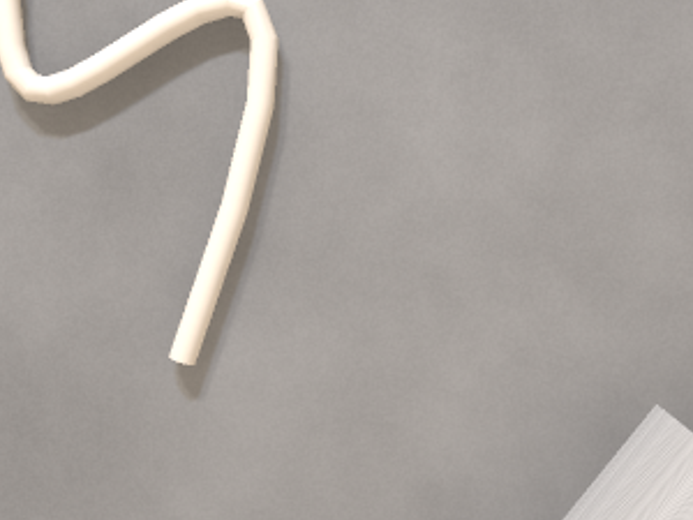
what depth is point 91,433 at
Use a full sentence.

The distance from the camera to point 91,433 is 23.2 cm.

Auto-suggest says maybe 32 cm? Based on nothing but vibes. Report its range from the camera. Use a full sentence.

Seen from the camera, point 91,433 lies at a depth of 23.2 cm.

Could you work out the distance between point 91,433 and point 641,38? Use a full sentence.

Going straight from point 91,433 to point 641,38 covers 15 cm.

